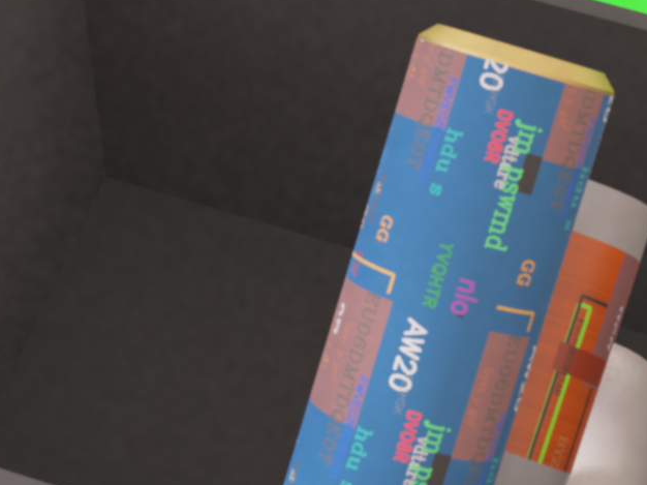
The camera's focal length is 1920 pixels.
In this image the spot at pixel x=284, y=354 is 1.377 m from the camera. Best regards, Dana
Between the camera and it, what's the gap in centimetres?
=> 137.7
